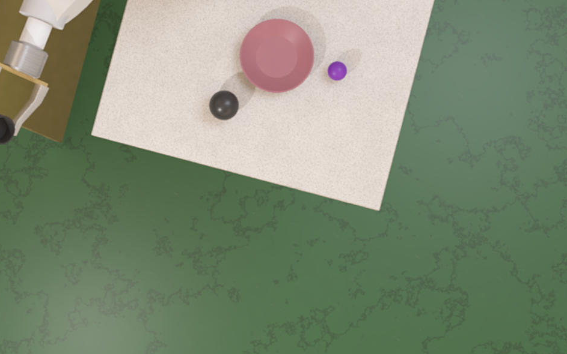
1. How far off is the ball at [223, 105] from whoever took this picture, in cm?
It's about 252 centimeters away.
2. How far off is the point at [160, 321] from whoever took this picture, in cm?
Its depth is about 345 centimeters.
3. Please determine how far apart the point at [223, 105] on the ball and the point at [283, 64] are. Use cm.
Roughly 15 centimeters in a straight line.
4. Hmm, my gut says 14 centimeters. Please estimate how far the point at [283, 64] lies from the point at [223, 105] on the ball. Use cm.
Approximately 15 centimeters.
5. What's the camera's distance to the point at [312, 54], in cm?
Approximately 256 centimeters.
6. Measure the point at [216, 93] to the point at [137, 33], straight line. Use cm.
Roughly 20 centimeters in a straight line.
